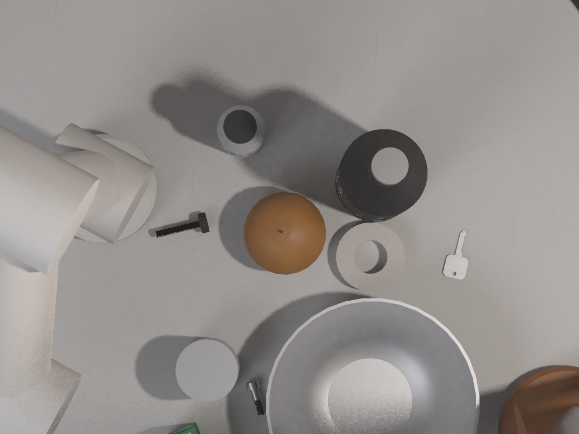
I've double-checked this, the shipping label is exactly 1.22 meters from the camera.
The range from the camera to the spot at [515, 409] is 1.91 meters.
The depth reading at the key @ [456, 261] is 2.04 meters.
